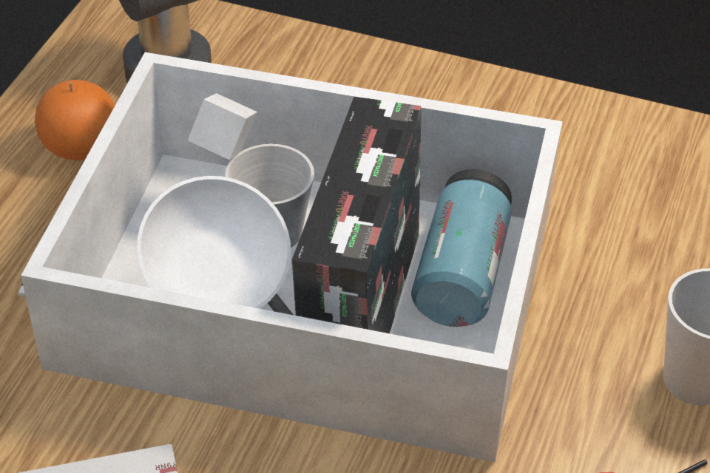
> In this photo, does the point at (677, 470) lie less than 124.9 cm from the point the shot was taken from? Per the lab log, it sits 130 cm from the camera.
No
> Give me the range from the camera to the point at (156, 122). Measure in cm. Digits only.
153.4
